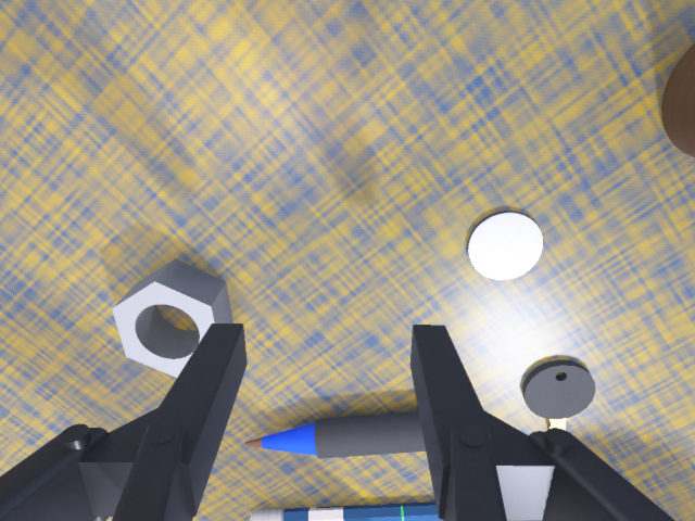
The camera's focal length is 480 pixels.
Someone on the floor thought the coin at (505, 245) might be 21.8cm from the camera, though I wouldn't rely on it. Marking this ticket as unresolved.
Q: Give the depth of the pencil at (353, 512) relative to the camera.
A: 20.5cm
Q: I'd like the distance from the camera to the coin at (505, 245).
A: 15.3cm
